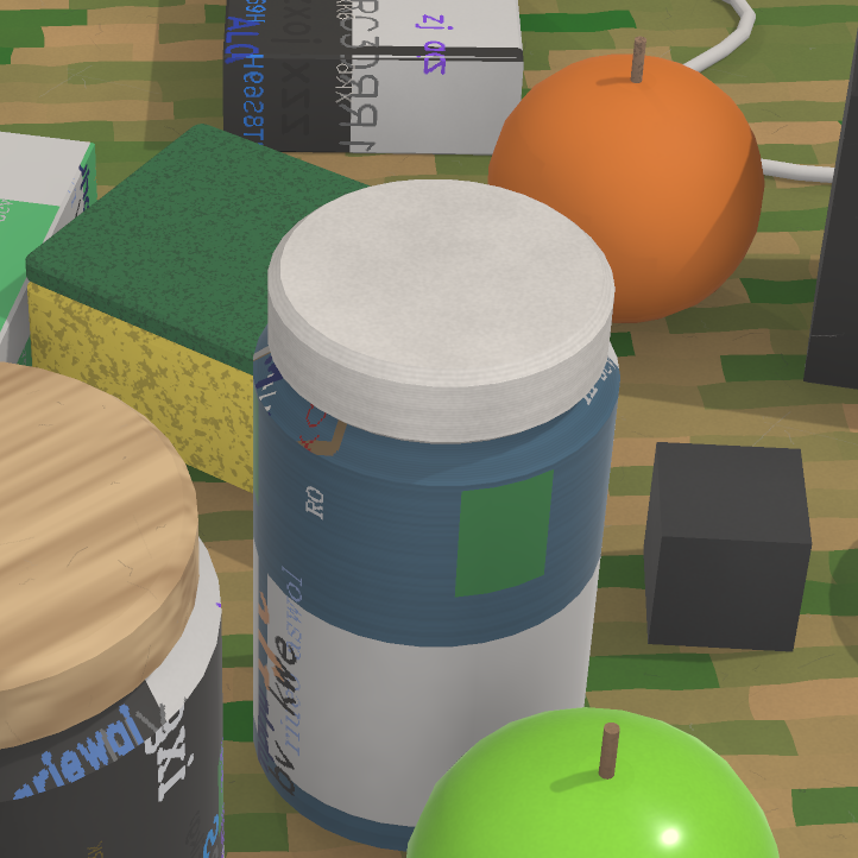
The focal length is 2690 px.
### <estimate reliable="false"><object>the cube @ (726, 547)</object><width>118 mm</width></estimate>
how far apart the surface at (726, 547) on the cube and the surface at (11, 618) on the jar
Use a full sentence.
The surface at (726, 547) on the cube and the surface at (11, 618) on the jar are 187 mm apart.

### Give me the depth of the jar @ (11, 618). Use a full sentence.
In camera coordinates, the jar @ (11, 618) has a depth of 370 mm.

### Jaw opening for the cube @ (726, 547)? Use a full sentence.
The span of the cube @ (726, 547) from edge to edge is 32 mm.

